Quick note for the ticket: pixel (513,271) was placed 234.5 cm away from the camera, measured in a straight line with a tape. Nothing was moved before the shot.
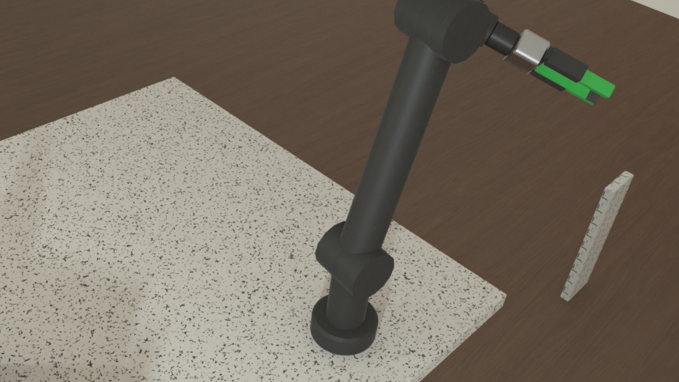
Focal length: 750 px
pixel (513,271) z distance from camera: 234.5 cm
